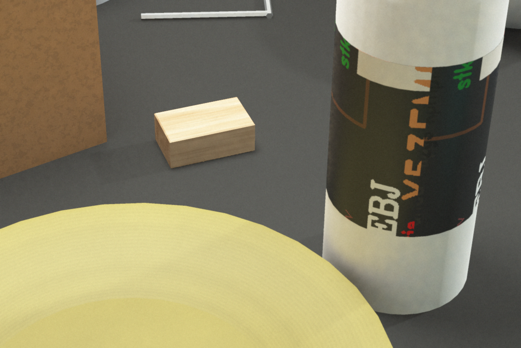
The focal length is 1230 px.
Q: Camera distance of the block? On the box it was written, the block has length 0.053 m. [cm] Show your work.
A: Real span = 5.3 cm, as given
Edges: (157, 142), (253, 122)
Span in pixels = √((253 - 157)² + (142 - 122)²) = 98 px
Depth = focal length × real span / span in pixels = 1230 × 5.3 / 98 = 66.5 cm
